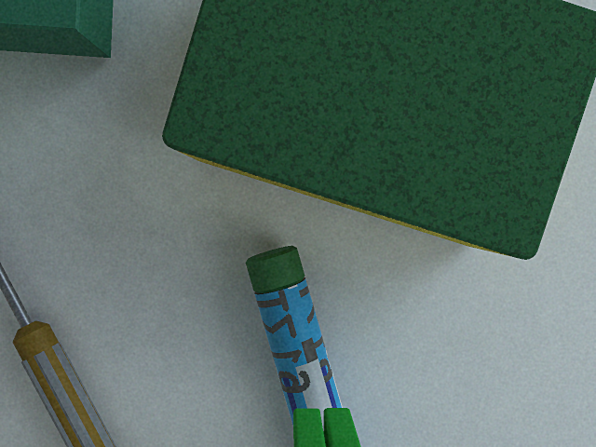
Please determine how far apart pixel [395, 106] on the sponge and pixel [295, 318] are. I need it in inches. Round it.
3in.
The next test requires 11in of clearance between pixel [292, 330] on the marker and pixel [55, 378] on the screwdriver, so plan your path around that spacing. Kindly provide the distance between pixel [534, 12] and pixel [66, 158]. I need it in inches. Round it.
6in.
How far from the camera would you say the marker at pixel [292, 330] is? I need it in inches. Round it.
6in.
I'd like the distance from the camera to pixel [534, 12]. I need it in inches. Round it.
5in.
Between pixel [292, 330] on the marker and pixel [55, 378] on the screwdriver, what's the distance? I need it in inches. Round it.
3in.
